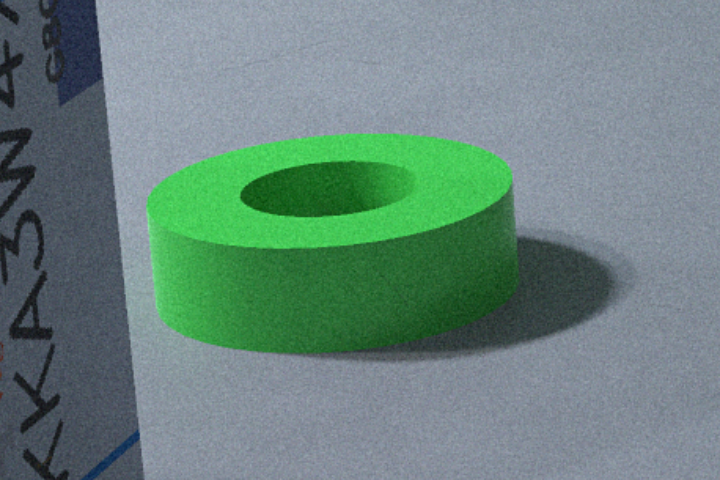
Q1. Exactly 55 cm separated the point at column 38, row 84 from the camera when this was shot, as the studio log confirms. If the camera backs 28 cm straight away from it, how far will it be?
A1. It works out to 83 cm.

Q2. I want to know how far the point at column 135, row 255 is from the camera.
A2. 72 cm from the camera.

